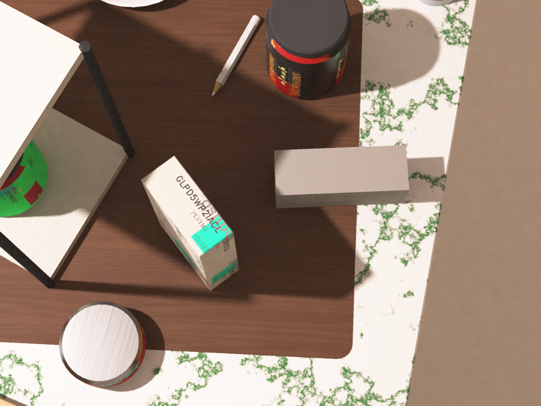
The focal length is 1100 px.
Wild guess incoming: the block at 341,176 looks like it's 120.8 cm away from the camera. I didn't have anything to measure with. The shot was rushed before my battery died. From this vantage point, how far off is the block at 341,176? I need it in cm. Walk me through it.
Actual span ≈ 13.6 cm
Endpoints: (274, 179), (407, 173)
Apparent span = √((407 - 274)² + (179 - 173)²) = 133 px
Depth = focal length × actual span / apparent span = 1100 × 13.6 / 133 = 112.5 cm
